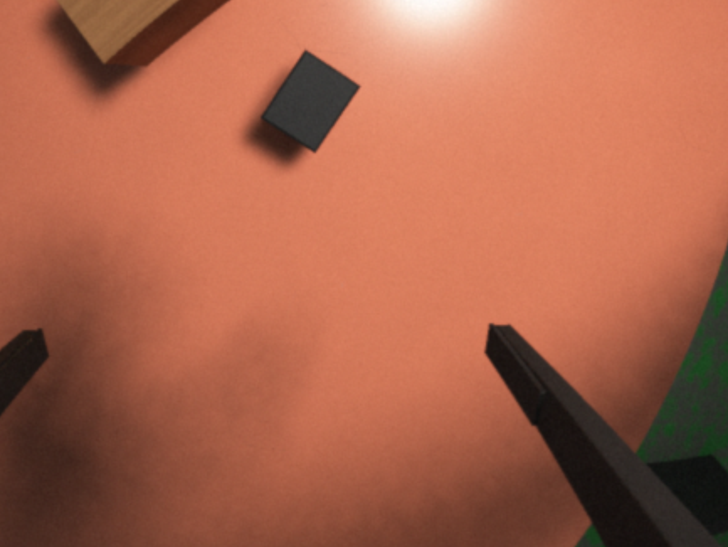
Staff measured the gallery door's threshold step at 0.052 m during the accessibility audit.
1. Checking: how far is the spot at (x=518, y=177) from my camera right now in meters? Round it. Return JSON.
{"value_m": 0.26}
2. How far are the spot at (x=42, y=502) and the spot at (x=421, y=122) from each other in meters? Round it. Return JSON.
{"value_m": 0.4}
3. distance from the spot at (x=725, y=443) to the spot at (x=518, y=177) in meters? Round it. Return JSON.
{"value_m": 2.14}
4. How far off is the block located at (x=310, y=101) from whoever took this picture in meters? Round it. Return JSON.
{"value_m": 0.19}
